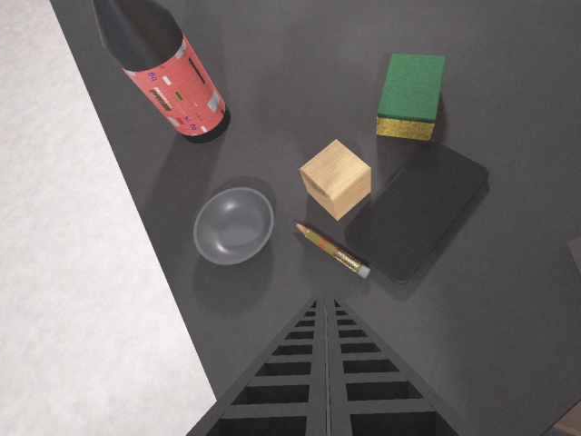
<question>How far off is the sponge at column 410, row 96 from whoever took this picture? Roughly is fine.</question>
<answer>Around 28 centimeters.</answer>
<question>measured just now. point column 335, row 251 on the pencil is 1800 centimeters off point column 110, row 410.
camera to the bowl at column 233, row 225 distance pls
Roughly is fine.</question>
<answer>About 31 centimeters from the camera.</answer>
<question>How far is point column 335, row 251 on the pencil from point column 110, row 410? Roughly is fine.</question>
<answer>It looks closer to 134 centimeters, so I'd double-check that 1800 centimeters.</answer>
